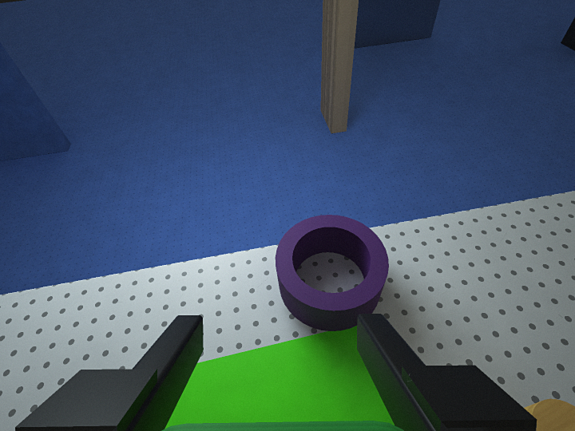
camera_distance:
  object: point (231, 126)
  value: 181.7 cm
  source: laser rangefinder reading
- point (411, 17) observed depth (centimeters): 227.6
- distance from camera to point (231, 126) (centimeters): 181.7
